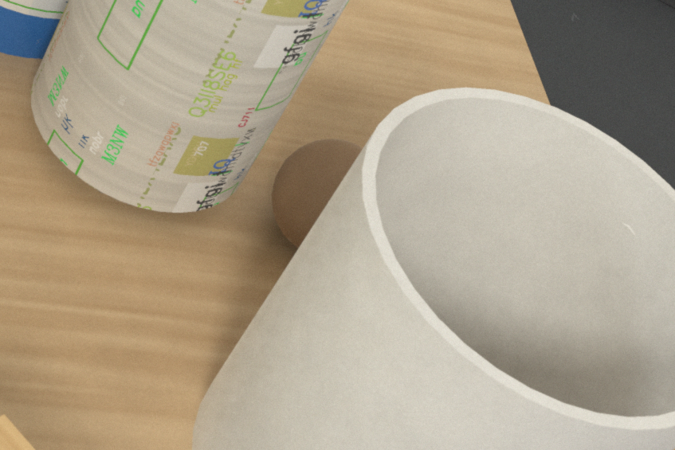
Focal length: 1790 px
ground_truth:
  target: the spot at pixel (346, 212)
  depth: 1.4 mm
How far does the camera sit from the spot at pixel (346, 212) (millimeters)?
1.4 mm can't be right. It looks like about 361 mm.
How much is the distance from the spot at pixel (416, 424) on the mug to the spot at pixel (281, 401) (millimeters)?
about 38 mm
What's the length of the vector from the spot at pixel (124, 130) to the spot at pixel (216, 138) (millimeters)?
about 22 mm
